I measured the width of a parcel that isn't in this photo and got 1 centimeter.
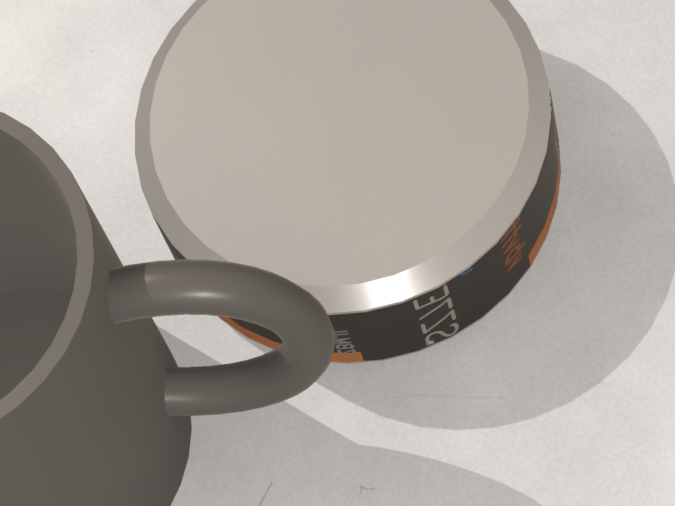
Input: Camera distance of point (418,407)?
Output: about 55.2 centimeters
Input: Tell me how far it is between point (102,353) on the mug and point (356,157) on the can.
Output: about 7.7 centimeters
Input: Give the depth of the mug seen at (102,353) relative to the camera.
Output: about 48.9 centimeters
